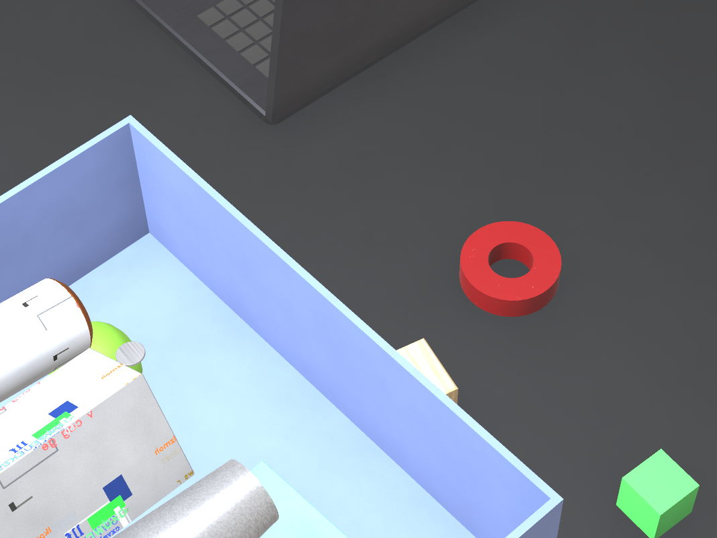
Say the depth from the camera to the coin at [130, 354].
103.6 cm.
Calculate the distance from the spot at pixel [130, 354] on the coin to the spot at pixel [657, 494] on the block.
34.5 cm.
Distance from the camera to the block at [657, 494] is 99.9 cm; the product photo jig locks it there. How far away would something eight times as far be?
799.2 cm.
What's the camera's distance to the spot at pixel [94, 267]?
115.2 cm.
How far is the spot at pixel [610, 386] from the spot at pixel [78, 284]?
37.9 cm.
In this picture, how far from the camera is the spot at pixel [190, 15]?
129.9 cm.
